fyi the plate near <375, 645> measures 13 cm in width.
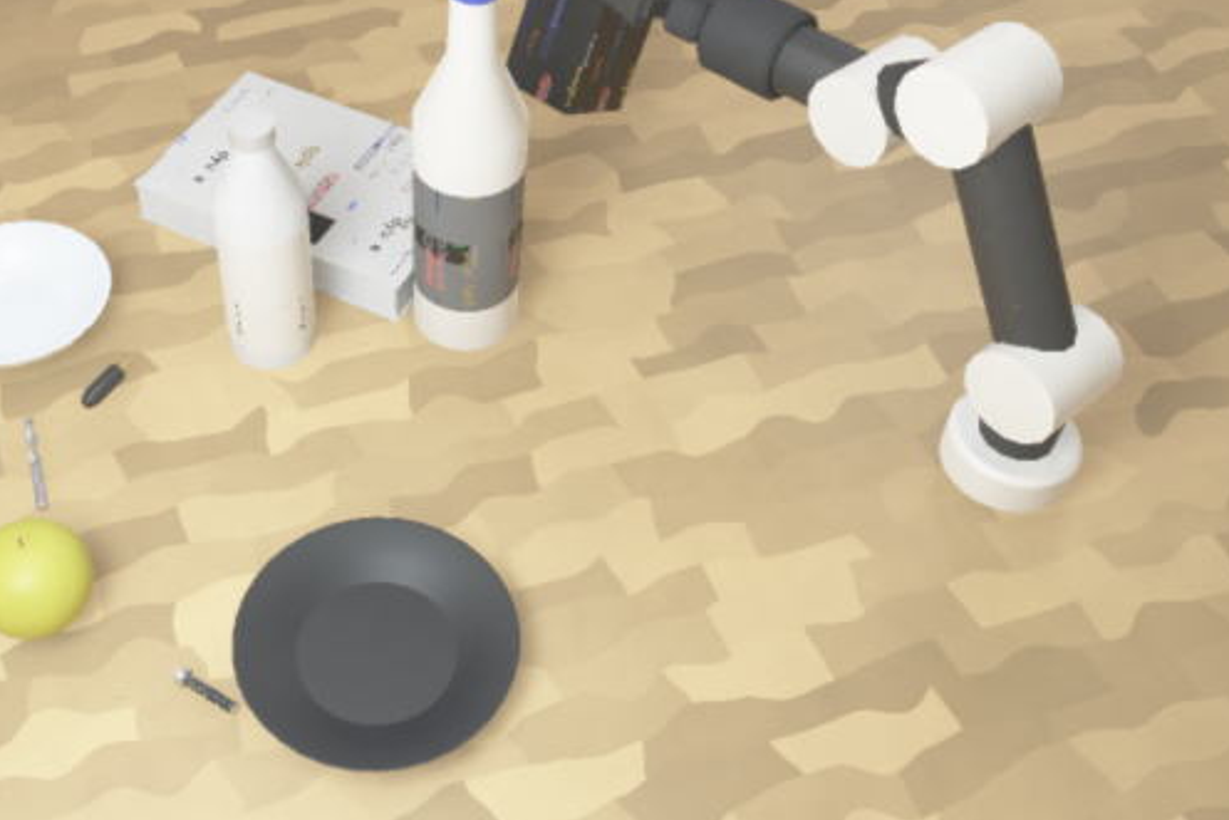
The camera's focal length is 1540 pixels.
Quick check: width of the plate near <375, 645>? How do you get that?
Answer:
True size ≈ 13.0 cm (from the question)
So the width is 13.0 cm.
